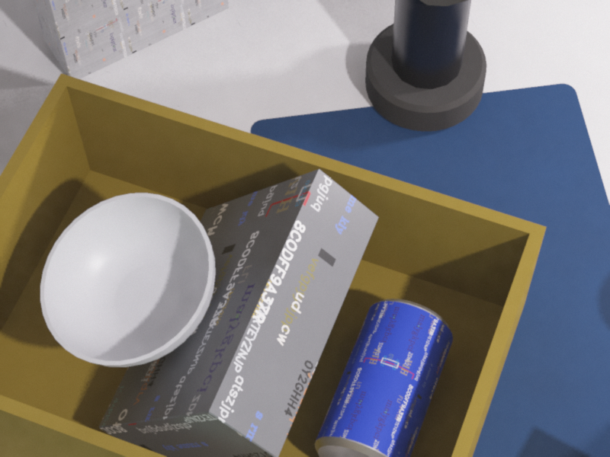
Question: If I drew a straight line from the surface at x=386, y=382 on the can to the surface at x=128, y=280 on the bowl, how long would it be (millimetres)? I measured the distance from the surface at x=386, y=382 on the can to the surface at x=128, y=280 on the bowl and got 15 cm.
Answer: 150 millimetres

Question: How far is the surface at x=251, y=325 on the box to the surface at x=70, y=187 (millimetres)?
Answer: 206 millimetres

